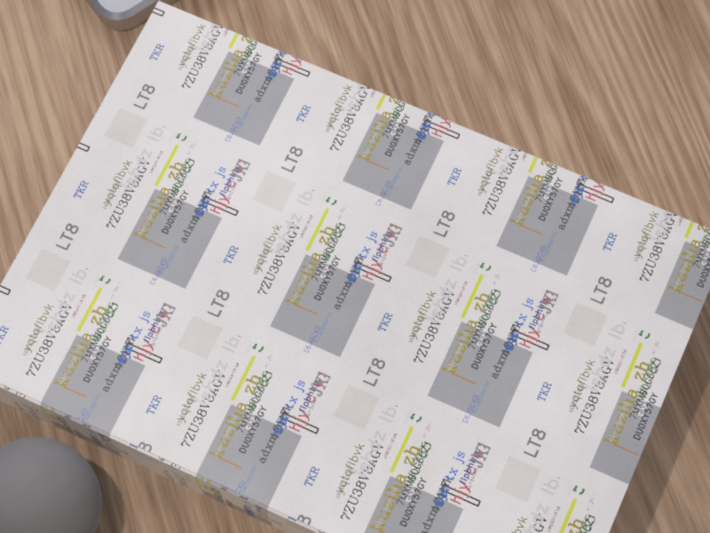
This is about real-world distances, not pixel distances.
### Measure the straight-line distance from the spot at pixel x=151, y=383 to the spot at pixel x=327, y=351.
2.3 inches.

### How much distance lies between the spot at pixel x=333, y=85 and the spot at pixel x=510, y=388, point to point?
4.8 inches.

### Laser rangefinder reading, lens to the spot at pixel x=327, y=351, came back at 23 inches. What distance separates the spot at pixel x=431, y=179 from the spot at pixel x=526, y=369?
3 inches.

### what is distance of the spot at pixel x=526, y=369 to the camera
22.9 inches.

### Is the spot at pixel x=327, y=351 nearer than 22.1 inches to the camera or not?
Nope.

